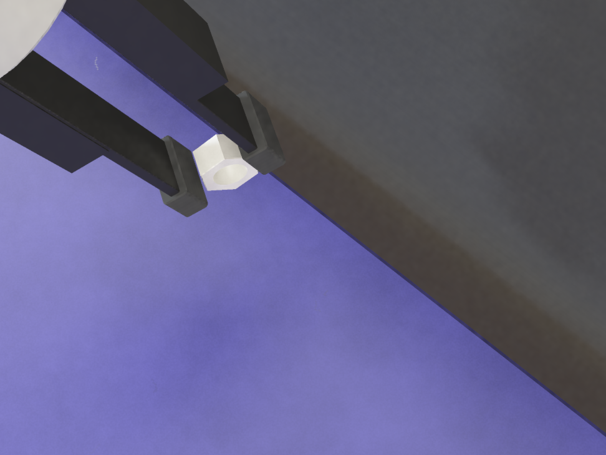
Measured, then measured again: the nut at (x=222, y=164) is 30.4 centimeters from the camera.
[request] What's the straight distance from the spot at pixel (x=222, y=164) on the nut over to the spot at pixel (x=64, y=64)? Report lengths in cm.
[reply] 14.5
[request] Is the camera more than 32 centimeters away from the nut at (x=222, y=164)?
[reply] no
